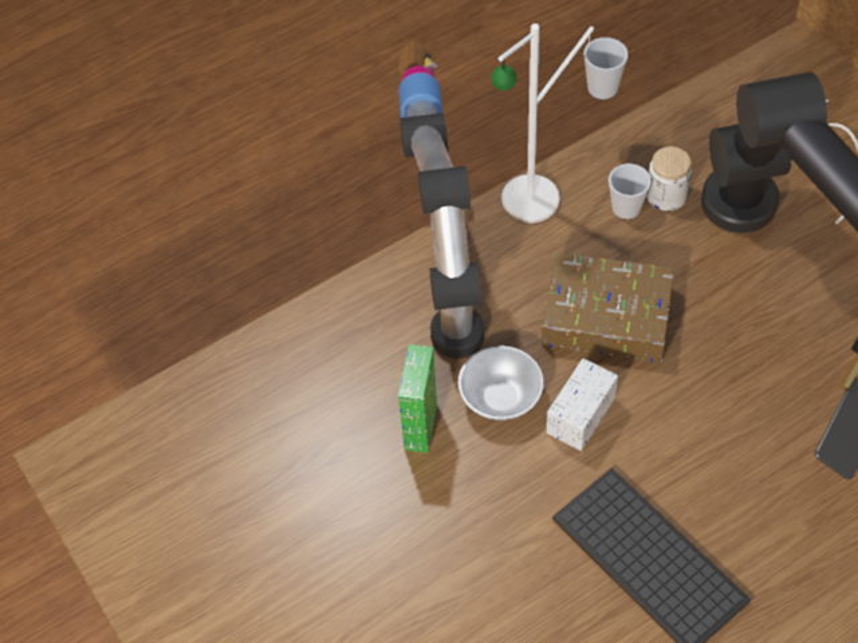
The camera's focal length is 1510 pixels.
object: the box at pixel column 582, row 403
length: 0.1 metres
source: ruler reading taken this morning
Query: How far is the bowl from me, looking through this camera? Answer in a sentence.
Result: It's 1.88 metres away.
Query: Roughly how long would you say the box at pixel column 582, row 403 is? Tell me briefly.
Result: 0.1 metres end to end.
